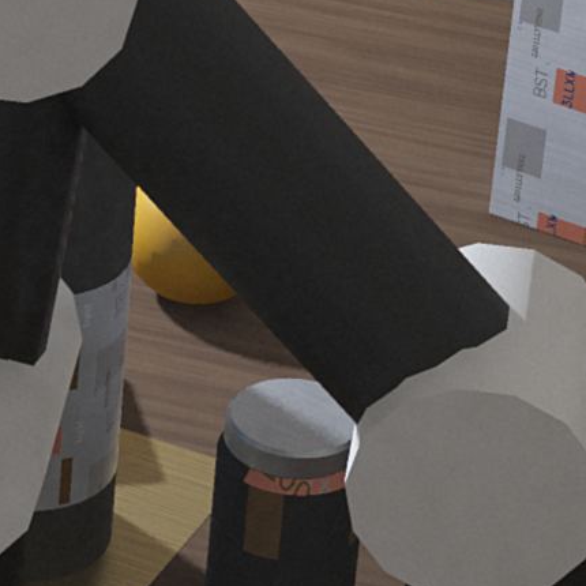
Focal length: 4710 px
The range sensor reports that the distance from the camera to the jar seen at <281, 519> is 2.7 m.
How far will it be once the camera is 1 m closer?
1.7 m

